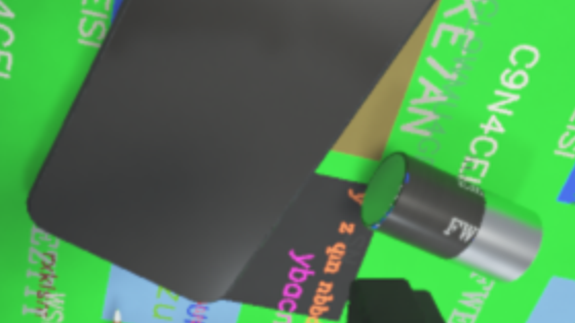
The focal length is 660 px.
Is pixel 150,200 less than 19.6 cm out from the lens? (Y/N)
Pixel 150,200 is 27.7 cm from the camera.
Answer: N
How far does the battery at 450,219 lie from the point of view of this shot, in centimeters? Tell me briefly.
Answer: Along the camera's viewing axis, the battery at 450,219 is 26.8 cm out.
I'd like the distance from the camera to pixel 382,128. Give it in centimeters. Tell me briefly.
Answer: Pixel 382,128 has a depth from the camera of 28.7 cm.
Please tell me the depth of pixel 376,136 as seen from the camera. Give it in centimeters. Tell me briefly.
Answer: The depth of pixel 376,136 is 28.8 cm.
